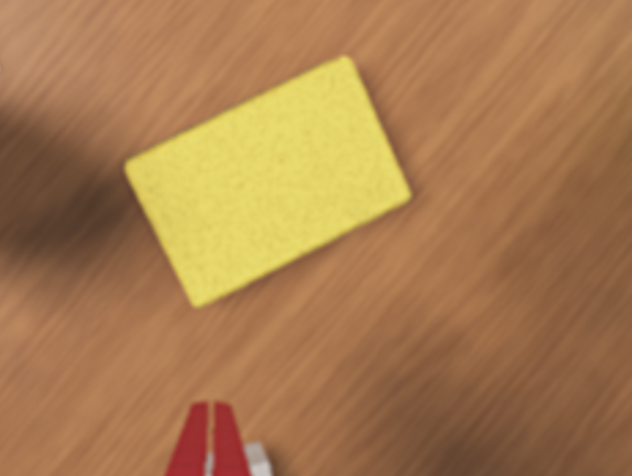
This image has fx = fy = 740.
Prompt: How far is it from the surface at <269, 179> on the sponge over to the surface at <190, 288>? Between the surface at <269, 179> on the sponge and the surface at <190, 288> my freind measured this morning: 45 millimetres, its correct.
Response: 45 millimetres

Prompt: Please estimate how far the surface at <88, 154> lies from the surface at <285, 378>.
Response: roughly 112 millimetres

